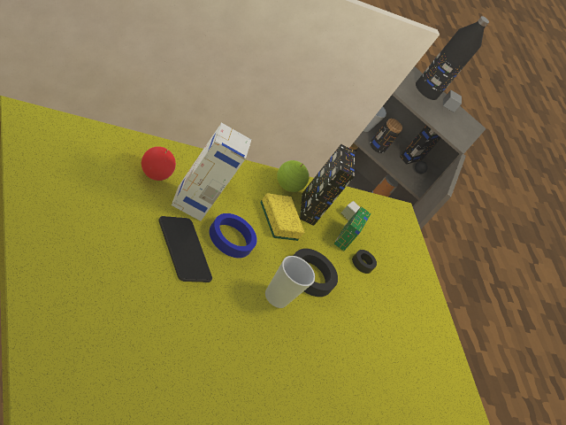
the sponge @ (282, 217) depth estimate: 2.33m
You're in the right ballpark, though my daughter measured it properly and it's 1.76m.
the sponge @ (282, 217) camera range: 1.76m
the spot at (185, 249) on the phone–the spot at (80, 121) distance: 0.28m
